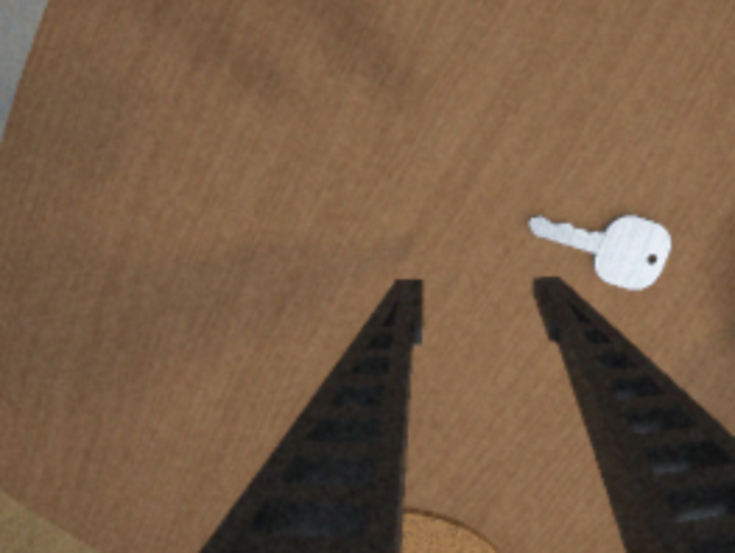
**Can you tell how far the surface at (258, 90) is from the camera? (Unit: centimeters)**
20 cm

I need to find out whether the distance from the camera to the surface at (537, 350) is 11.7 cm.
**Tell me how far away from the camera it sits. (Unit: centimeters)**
22.5 cm

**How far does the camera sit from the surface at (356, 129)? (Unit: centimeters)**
20.2 cm

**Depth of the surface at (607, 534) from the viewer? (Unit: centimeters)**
25.8 cm

